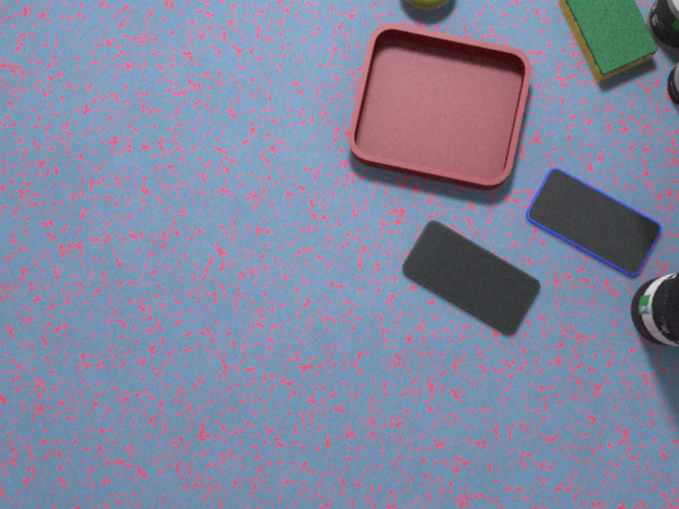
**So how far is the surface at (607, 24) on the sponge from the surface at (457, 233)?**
about 28 cm

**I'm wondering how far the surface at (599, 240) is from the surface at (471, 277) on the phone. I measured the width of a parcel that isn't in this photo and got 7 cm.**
about 15 cm

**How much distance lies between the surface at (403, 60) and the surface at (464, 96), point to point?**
about 8 cm

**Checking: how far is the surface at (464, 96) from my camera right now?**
about 112 cm

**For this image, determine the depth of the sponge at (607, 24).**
about 108 cm

